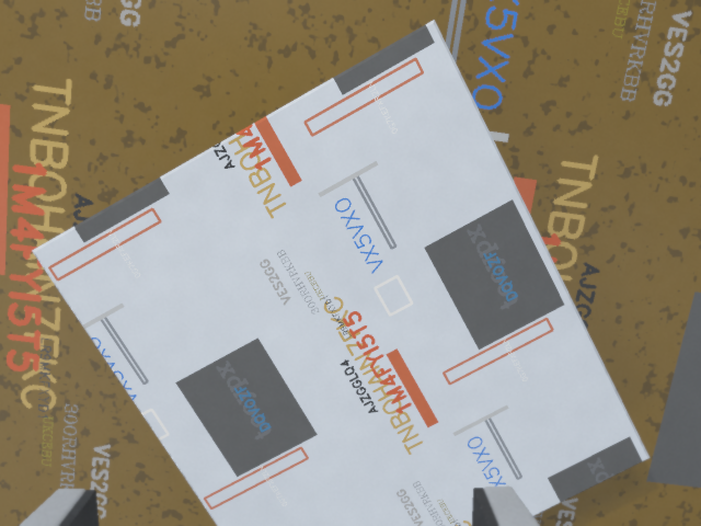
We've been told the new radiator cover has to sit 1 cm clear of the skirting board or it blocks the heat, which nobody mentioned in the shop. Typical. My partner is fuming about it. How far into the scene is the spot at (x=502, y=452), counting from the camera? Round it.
Approximately 19 cm.

